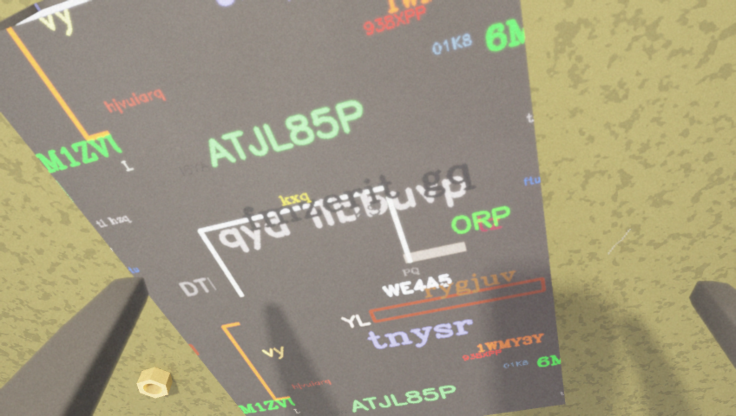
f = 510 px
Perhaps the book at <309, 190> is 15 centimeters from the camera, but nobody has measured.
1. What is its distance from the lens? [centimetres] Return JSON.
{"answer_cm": 12.9}
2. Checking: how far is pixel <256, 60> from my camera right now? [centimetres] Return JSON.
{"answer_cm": 10.9}
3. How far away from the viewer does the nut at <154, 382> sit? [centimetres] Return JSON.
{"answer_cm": 22.9}
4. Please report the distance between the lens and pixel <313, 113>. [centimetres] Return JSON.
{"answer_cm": 11.6}
